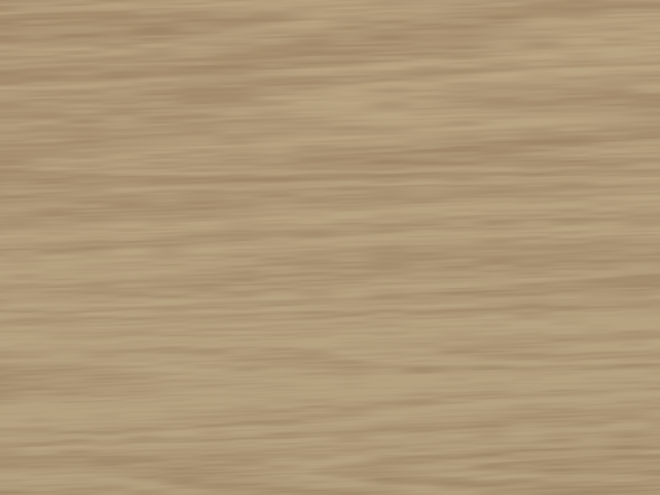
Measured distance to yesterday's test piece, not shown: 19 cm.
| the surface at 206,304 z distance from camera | 72 cm |
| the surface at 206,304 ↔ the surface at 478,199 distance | 10 cm |
